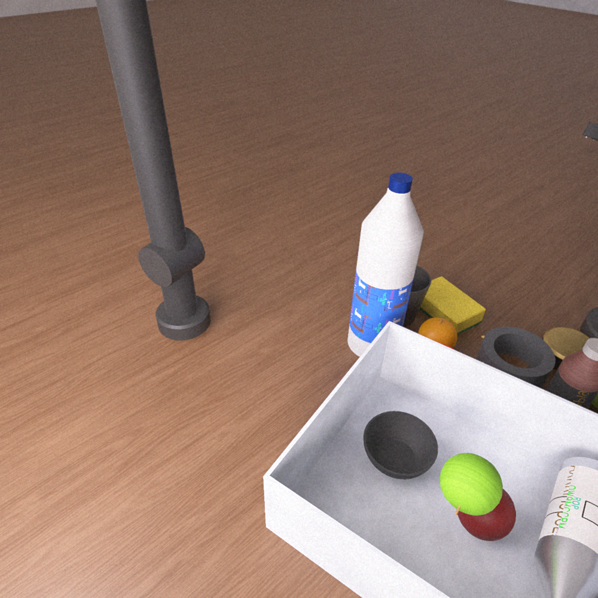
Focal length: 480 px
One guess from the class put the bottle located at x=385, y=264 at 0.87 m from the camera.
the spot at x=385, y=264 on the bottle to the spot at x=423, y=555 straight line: 0.37 m.
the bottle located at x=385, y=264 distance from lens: 0.673 m.
